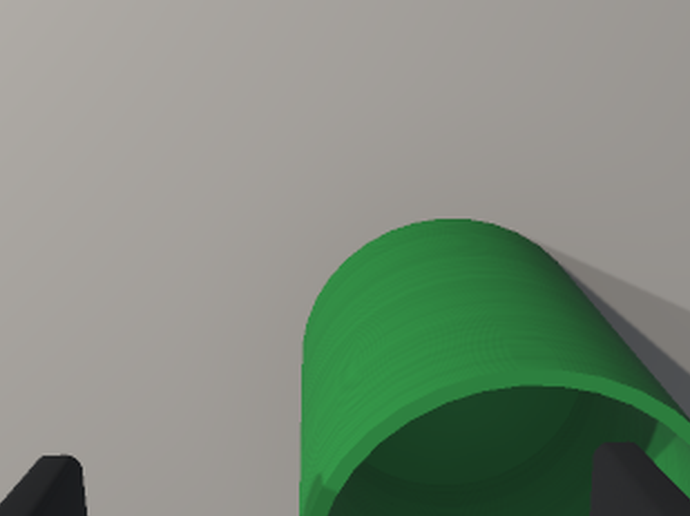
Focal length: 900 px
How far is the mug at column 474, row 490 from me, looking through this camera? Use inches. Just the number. 10
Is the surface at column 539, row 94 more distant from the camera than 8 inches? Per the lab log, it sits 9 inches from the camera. Yes
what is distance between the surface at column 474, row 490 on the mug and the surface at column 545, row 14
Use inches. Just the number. 5
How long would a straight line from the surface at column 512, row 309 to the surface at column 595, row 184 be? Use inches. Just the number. 3
